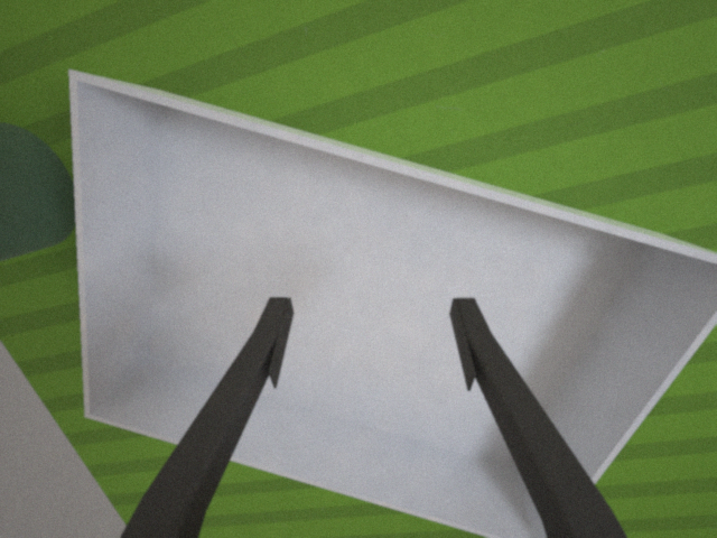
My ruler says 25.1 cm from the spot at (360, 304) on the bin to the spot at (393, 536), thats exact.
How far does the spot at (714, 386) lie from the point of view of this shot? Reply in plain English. The depth is 23.8 cm.
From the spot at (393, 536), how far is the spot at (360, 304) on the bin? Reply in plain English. I get 25.1 cm.
